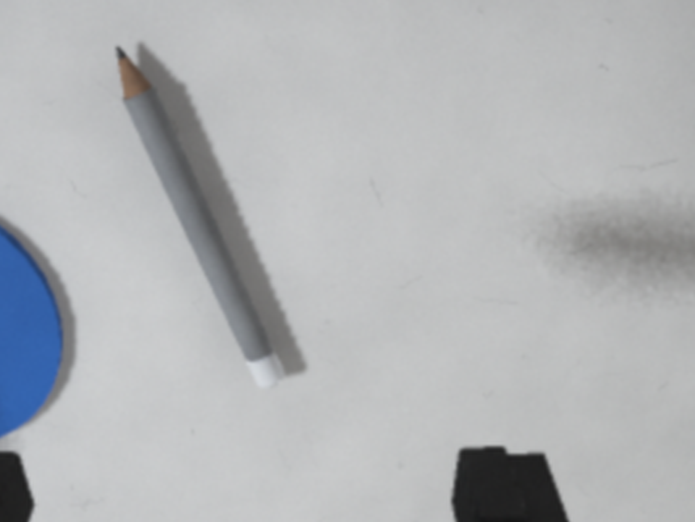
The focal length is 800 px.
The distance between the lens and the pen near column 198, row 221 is 20.6 cm.
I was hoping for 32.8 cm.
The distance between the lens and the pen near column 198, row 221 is 20.6 cm.
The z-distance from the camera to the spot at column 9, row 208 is 20.7 cm.
